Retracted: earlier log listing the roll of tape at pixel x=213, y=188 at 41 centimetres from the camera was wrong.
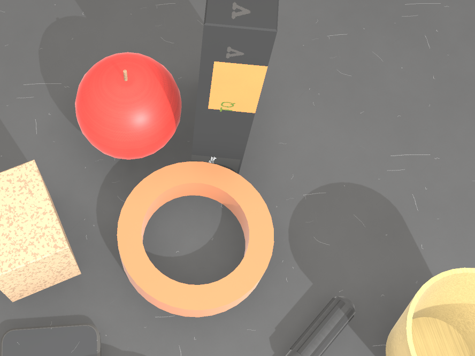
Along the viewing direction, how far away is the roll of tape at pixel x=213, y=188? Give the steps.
Physical size ≈ 10.9 cm
Opposite edges: (117, 239), (273, 239)
Size in the image = 273 - 117 = 156 px
Focal length ≈ 620 px
Depth = focal length * physical size / size in the image = 620 * 10.9 / 156 = 43.3 cm
